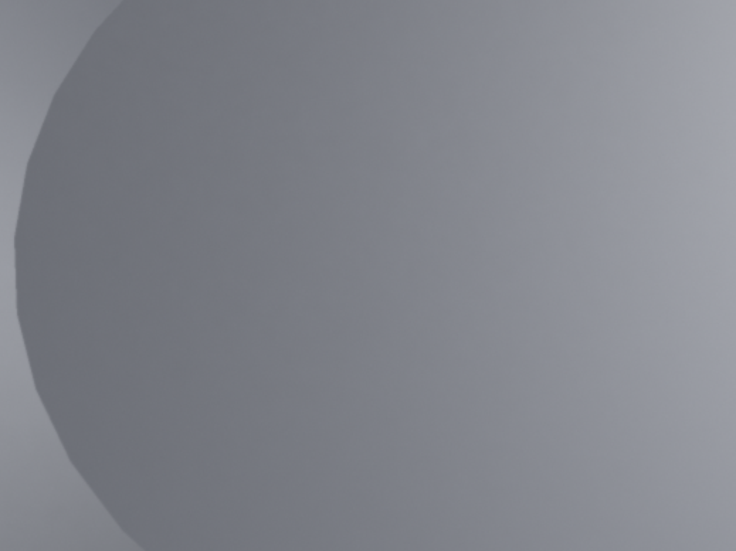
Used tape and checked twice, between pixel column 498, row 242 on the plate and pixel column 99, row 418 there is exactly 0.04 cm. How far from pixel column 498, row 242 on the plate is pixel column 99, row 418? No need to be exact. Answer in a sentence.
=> 0.04 cm can't be right. It looks like about 0.04 meters.
